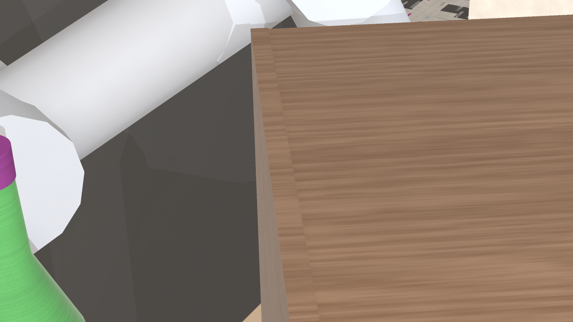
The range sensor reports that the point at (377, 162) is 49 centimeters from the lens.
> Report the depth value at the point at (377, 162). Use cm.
The answer is 49 centimeters.
